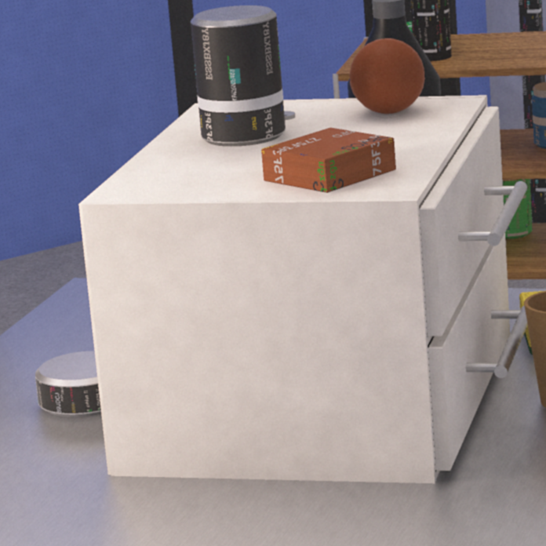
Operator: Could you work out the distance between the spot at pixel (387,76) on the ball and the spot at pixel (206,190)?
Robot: 0.25 m
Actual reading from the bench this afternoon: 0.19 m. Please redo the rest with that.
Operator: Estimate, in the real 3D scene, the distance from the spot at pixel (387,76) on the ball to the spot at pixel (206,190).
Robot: 0.19 m
